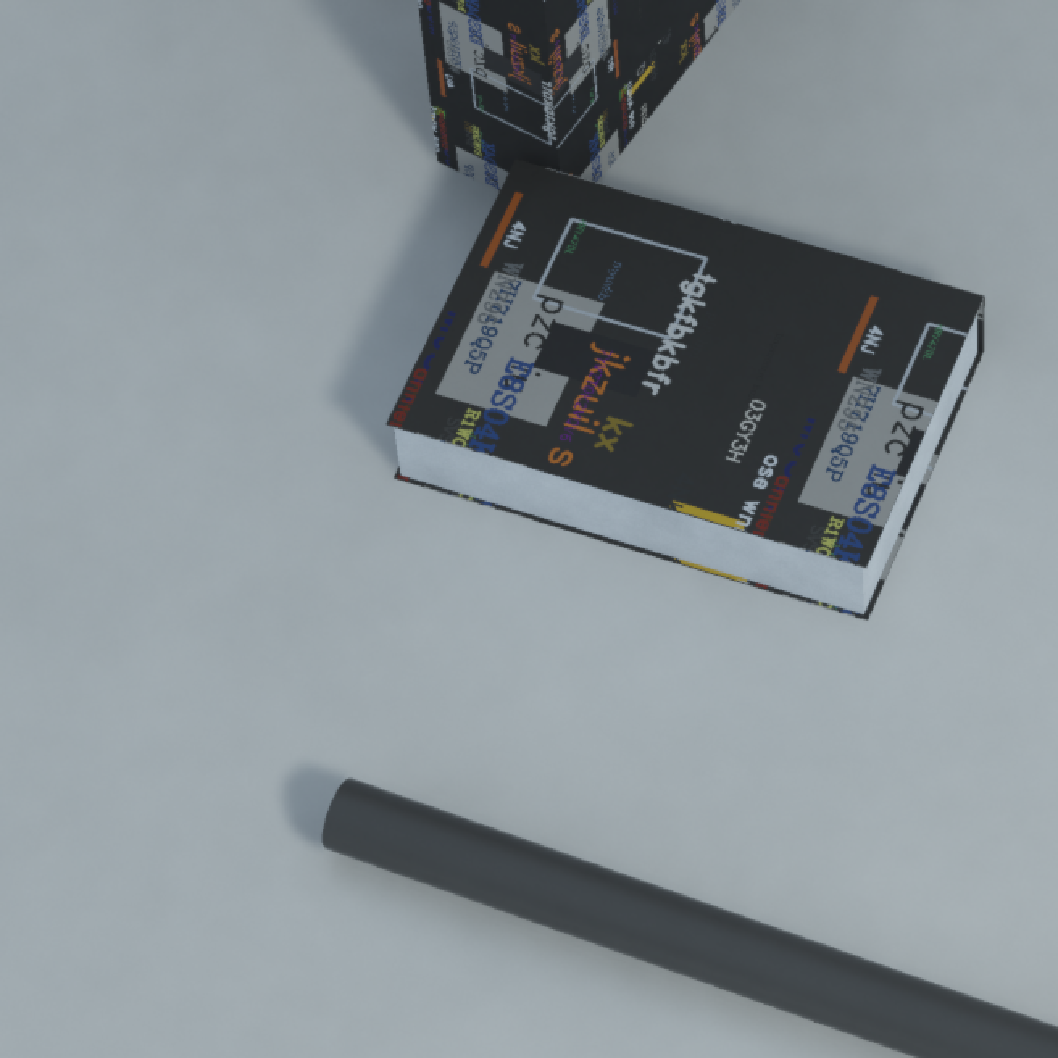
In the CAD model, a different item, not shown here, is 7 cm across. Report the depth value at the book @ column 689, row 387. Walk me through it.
Physical span ~ 12.4 cm
Endpoints: (635, 551), (734, 223)
Apparent span = sqrt((734 - 635)**2 + (551 - 223)**2) = 343 px
Focal length ~ 6290 px
Depth = focal length * physical span / apparent span = 6290 * 12.4 / 343 = 227.4 cm
